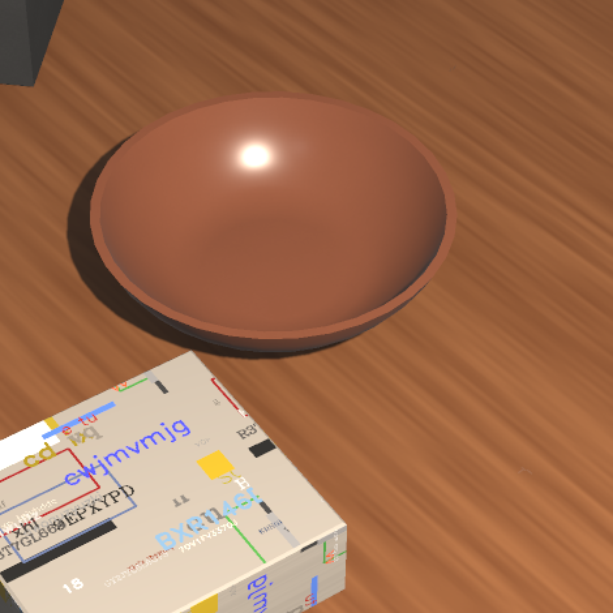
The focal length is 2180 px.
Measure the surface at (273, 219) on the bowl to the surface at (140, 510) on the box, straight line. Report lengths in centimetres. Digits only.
14.5
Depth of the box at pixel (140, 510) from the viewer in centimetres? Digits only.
56.9
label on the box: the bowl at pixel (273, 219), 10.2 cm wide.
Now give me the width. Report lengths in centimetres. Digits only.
10.2
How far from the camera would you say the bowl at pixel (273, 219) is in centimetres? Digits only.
64.4
